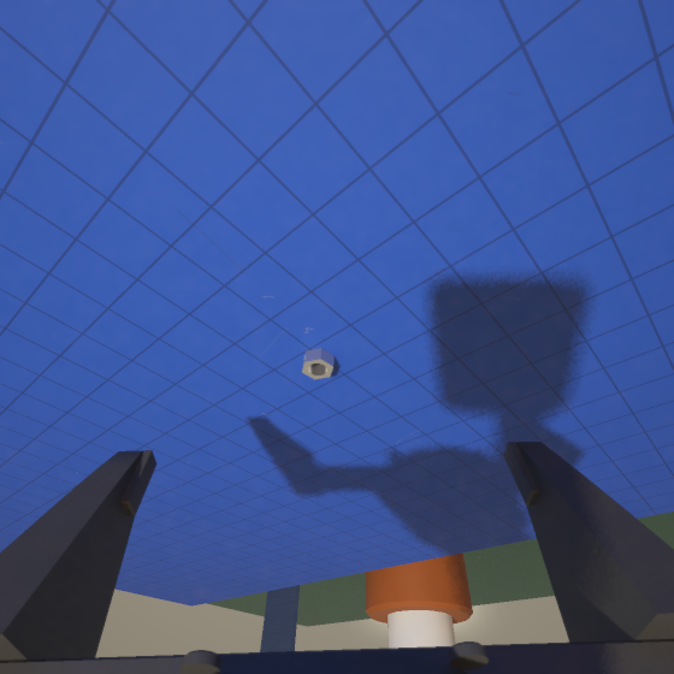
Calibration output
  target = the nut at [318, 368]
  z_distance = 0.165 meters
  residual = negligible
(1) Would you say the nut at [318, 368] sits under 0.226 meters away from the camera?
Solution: Yep
